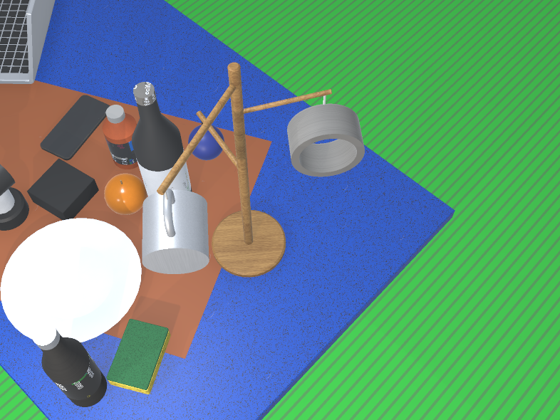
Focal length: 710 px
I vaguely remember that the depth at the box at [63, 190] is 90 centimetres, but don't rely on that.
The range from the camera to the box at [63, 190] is 123 centimetres.
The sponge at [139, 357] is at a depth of 109 centimetres.
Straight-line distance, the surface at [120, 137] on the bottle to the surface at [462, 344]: 117 centimetres.
